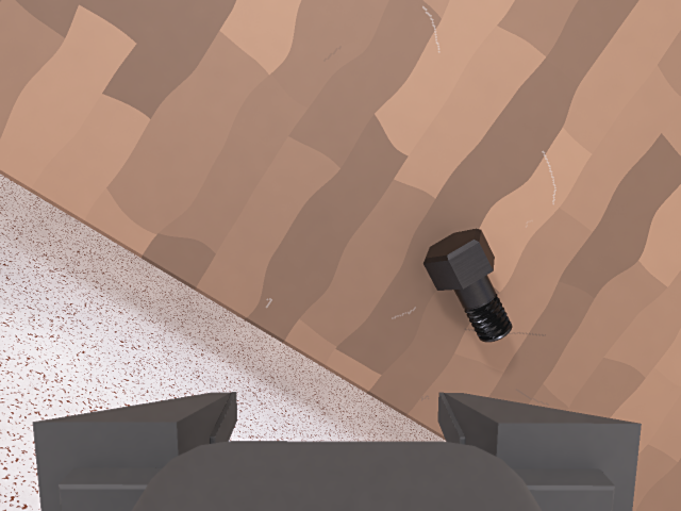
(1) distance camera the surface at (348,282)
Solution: Measured from the camera, the surface at (348,282) is 219 mm away.
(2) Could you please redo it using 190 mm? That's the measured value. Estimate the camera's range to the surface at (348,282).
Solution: The distance between the lens and the surface at (348,282) is 190 mm.
